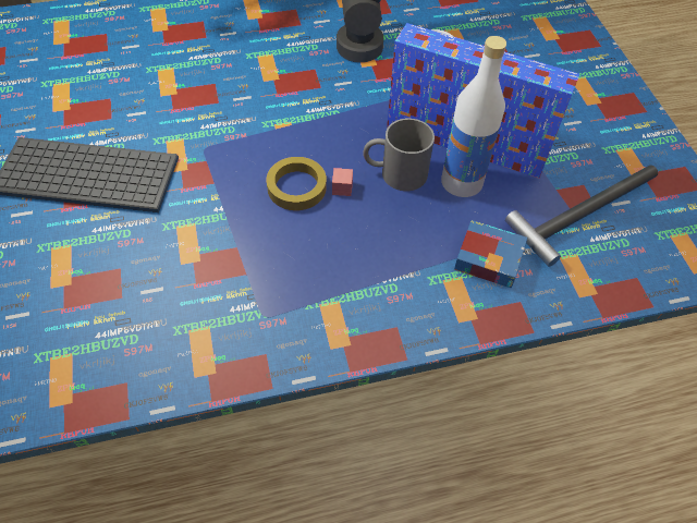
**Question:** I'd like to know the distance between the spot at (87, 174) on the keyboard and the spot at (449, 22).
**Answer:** Roughly 83.2 centimetres in a straight line.

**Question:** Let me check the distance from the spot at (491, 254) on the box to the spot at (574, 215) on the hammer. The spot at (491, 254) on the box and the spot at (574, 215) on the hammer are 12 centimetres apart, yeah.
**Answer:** It comes to 12 centimetres.

